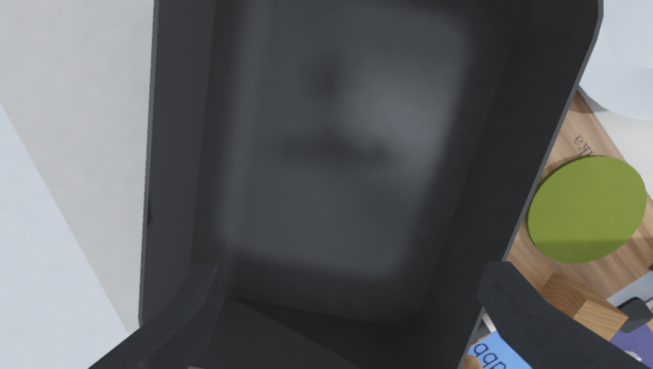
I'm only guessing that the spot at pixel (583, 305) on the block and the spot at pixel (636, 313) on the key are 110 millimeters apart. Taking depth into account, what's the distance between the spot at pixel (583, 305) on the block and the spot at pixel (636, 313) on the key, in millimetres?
89
